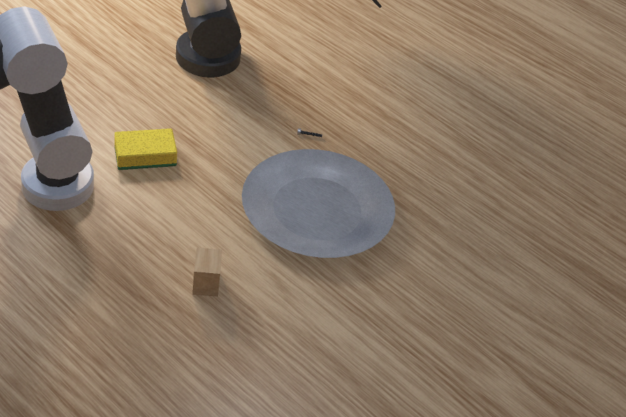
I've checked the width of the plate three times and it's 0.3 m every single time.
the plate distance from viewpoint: 2.1 m
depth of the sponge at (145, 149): 2.1 m
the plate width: 0.3 m
